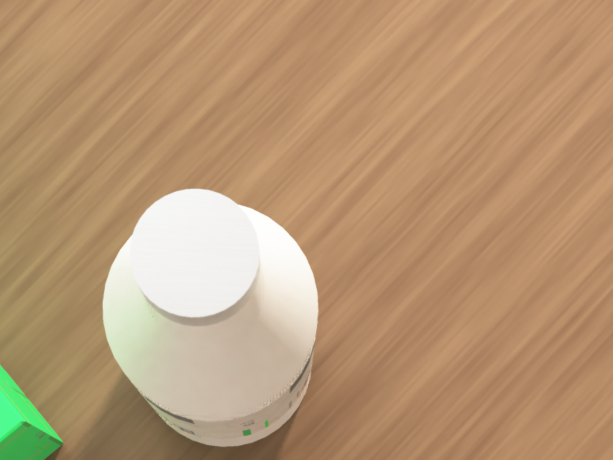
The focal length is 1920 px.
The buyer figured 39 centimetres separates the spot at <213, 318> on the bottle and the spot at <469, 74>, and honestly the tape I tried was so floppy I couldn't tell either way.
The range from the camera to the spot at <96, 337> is 67.1 centimetres.
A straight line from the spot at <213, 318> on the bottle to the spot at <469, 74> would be 26.7 centimetres long.
